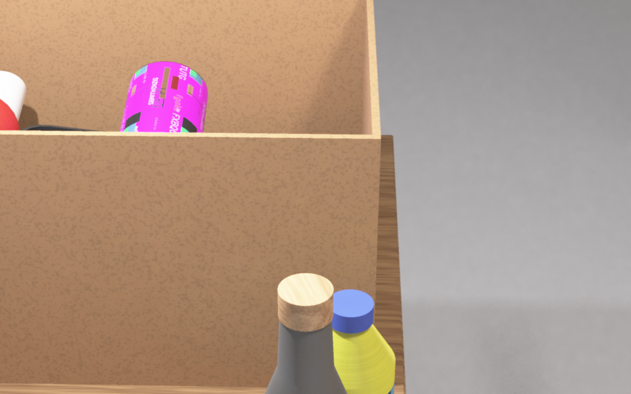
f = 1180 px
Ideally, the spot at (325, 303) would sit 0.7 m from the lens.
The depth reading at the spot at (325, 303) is 0.625 m.
